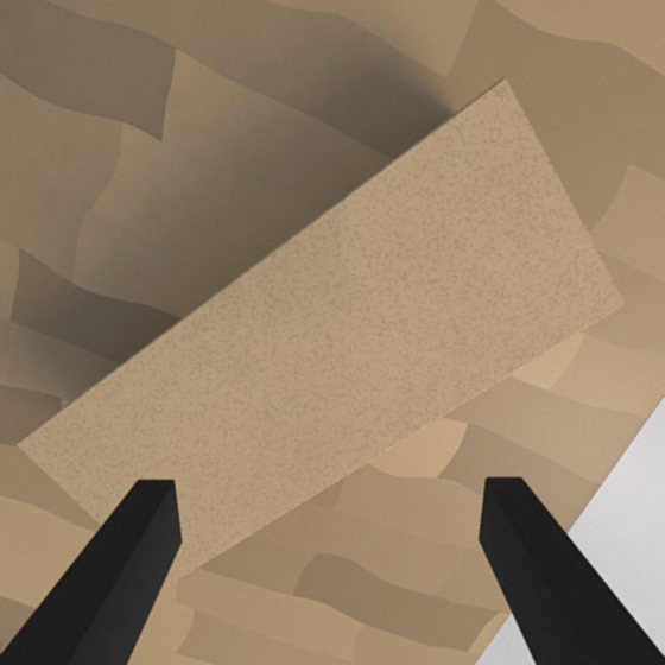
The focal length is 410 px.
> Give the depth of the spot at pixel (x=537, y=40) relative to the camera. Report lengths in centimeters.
18.5
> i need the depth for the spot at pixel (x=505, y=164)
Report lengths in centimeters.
14.5
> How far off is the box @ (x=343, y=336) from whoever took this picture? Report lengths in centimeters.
16.3
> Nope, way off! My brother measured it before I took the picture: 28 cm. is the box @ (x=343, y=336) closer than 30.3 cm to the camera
yep
